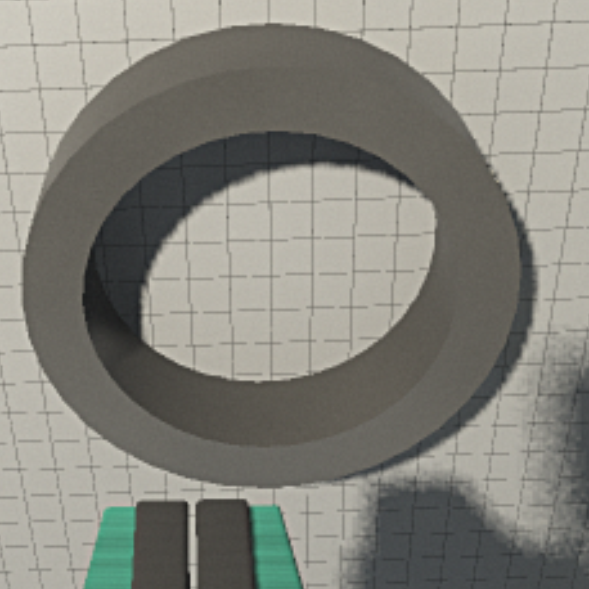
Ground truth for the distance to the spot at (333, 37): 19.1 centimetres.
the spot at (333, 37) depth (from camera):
19.1 centimetres
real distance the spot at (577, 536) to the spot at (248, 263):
12 centimetres
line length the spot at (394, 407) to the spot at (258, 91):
7.6 centimetres
